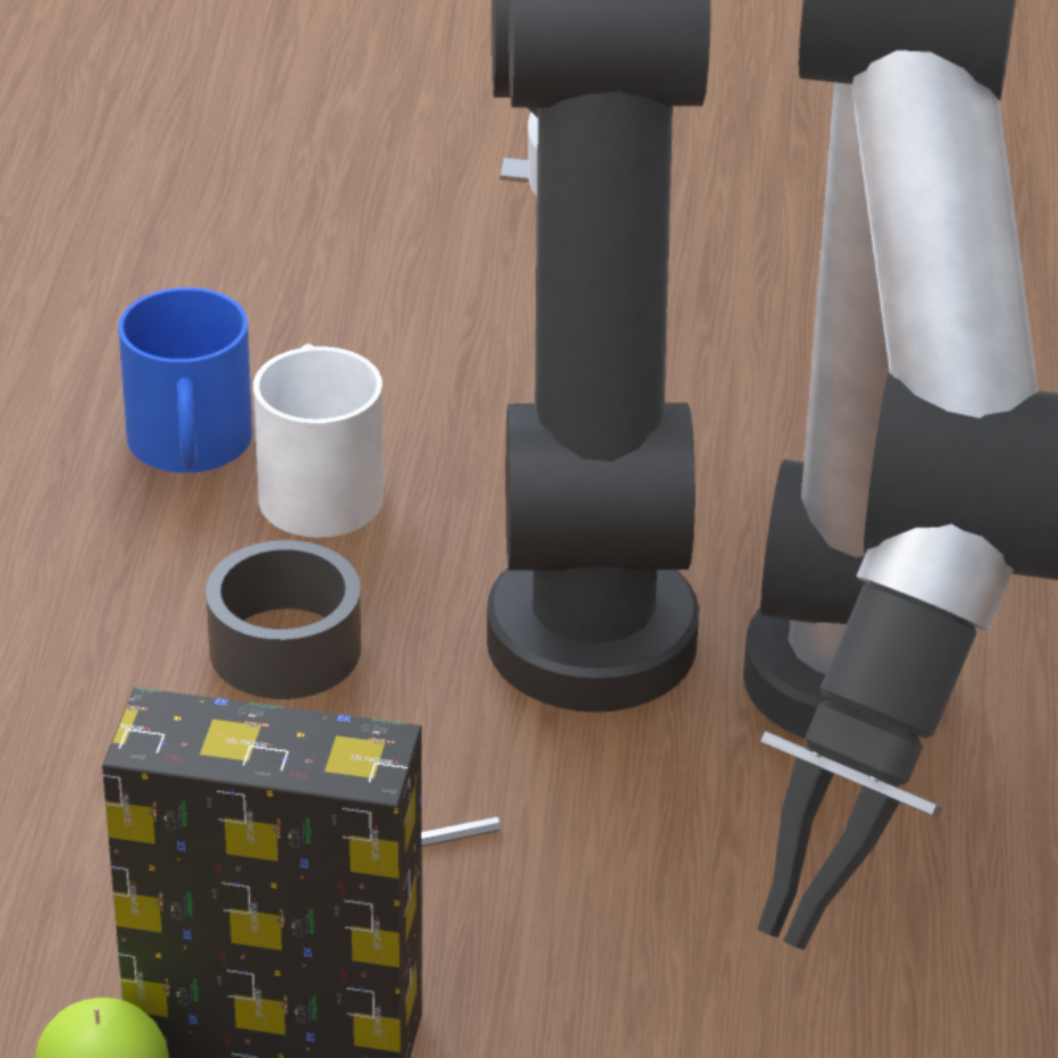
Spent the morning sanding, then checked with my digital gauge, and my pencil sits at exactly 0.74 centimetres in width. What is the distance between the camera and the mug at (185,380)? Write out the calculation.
Physical span ≈ 8.2 cm
Edge pixels: (123, 384), (249, 375)
Span in the image = √((249 - 123)² + (384 - 375)²) = 126 px
Focal length ≈ 3250 px
Depth = focal length · physical span / span in the image = 3250 · 8.2 / 126 = 211.5 cm
